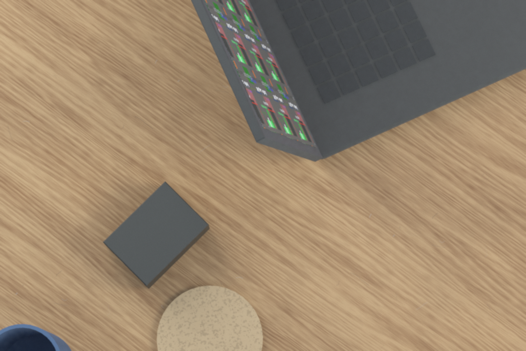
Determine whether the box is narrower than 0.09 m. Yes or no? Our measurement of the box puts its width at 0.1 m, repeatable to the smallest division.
no
